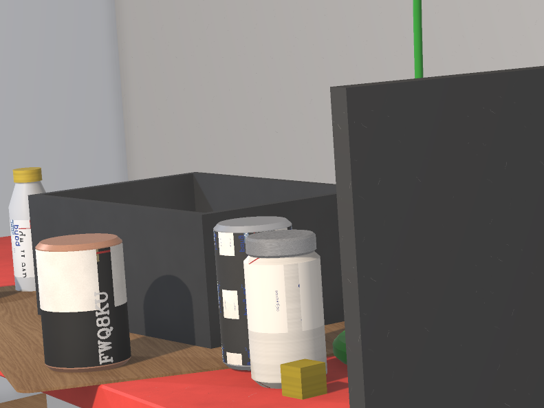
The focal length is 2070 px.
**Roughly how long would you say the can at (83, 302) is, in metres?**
0.12 meters

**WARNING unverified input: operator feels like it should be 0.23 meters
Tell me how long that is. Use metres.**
0.12 meters

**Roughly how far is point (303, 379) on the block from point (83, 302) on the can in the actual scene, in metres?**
0.24 meters

